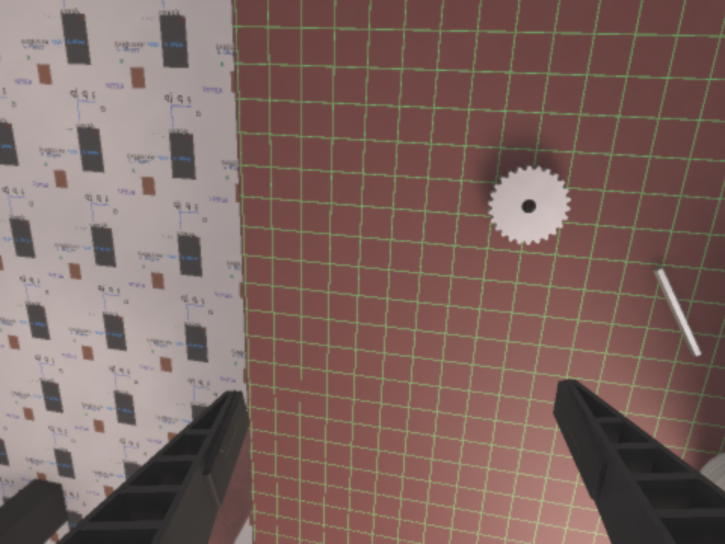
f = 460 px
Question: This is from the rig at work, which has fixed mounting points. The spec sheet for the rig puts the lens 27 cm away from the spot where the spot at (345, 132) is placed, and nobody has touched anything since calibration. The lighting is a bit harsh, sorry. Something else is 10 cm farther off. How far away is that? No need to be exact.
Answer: 37 cm

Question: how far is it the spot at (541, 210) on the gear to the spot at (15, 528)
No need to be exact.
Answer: 155 cm

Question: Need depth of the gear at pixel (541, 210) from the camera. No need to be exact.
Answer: 25 cm

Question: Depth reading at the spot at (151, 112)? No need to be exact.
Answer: 97 cm

